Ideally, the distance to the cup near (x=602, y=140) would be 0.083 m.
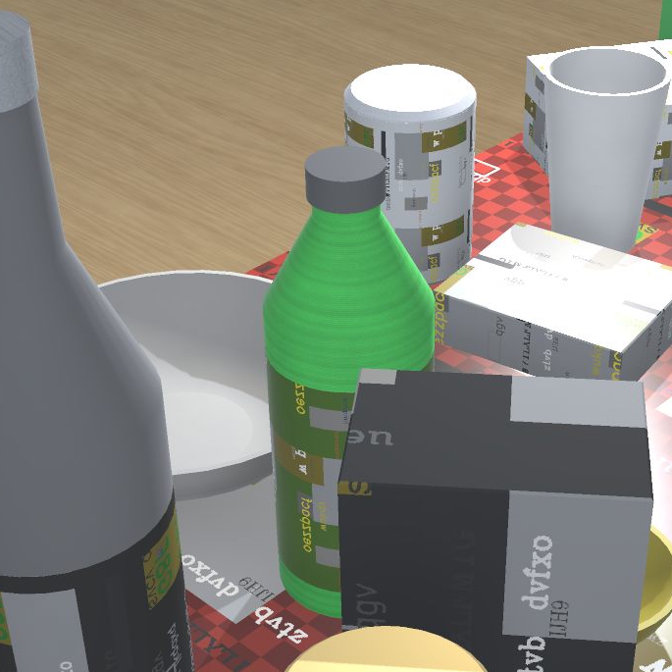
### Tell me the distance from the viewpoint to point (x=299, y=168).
2.775 m

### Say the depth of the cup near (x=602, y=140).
0.819 m

